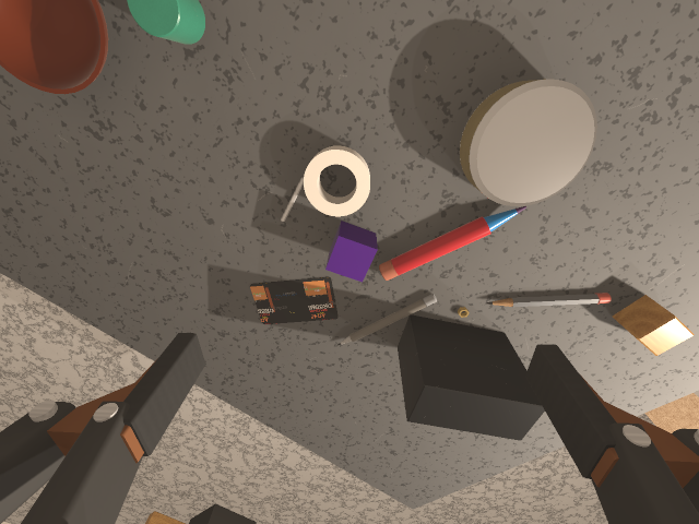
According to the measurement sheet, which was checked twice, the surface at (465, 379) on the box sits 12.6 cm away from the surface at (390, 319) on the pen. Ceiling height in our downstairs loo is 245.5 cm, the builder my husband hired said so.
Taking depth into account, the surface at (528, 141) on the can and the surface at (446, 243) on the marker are 13.4 cm apart.
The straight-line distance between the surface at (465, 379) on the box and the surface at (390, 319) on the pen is 12.6 cm.
